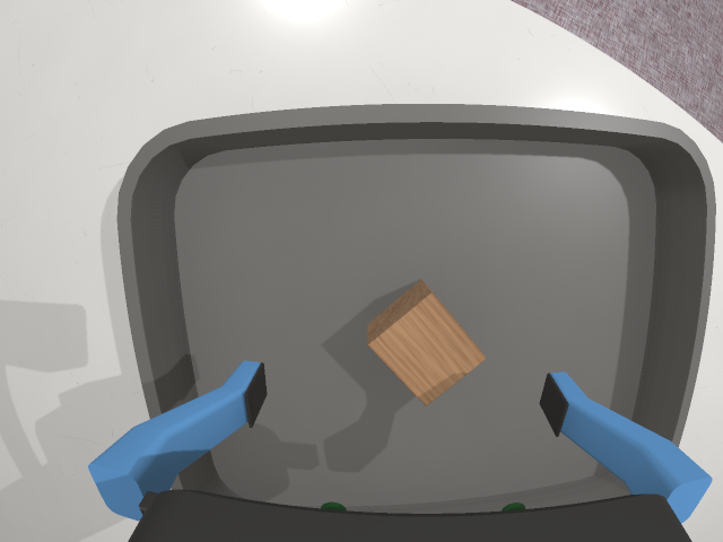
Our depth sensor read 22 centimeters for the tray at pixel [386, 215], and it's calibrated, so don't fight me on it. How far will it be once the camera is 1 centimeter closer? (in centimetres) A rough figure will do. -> 21 centimeters
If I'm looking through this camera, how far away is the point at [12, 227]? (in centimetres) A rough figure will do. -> 23 centimeters
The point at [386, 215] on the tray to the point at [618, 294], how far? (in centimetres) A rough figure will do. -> 16 centimeters
